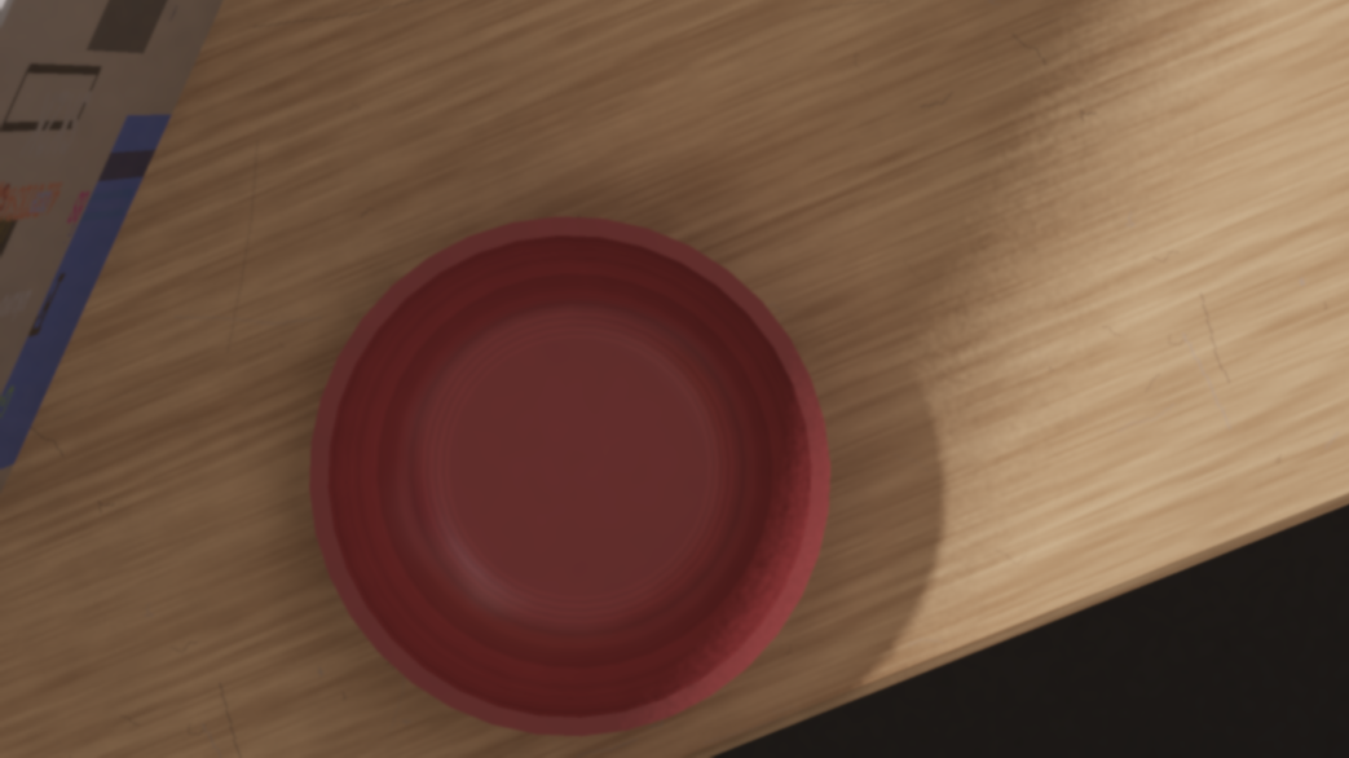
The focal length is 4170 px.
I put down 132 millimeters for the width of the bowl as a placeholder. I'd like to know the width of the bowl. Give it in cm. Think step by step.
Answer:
Depth ≈ 66.4 cm
Opposite edges: (323, 558), (815, 394)
Span in pixels = √((815 - 323)² + (558 - 394)²) = 519 px
Actual span = depth · span in pixels / focal length = 66.4 · 519 / 4170 = 8.3 cm
